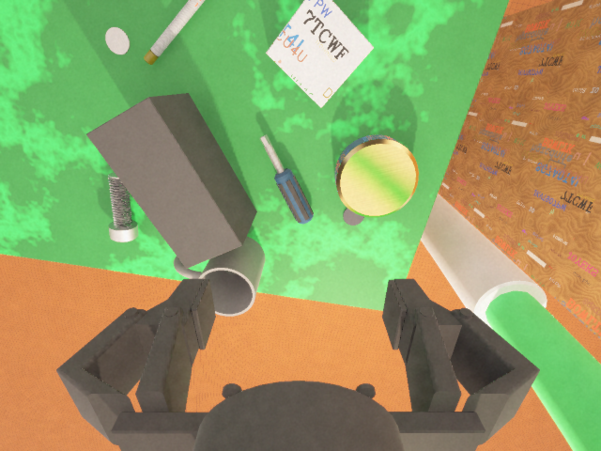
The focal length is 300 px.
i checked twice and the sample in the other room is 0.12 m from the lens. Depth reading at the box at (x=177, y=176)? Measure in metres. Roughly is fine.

About 0.27 m.

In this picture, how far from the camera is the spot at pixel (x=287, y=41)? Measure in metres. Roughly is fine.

Around 0.27 m.

